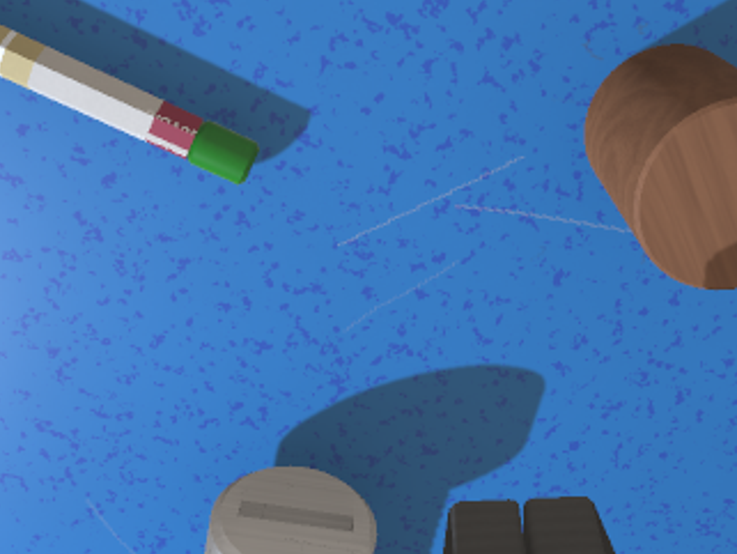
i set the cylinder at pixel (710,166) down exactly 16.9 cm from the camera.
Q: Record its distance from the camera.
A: 16.9 cm
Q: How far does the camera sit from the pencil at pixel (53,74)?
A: ~20.7 cm
